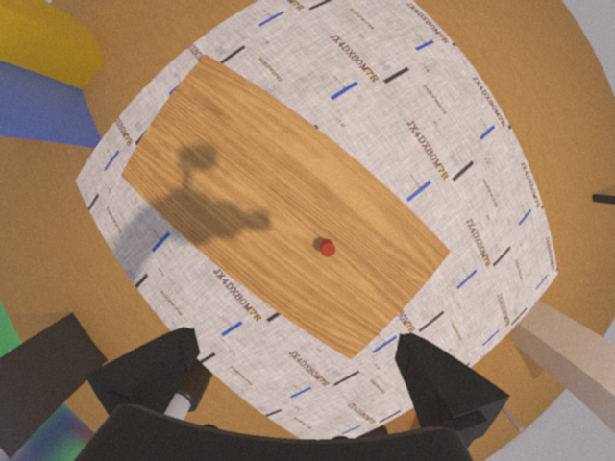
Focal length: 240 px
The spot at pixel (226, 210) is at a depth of 37 cm.
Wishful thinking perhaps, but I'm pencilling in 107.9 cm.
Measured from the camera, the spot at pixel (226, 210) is 37 cm away.
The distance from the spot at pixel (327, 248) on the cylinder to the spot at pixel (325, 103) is 22.7 cm.
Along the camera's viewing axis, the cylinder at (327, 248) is 34.9 cm out.
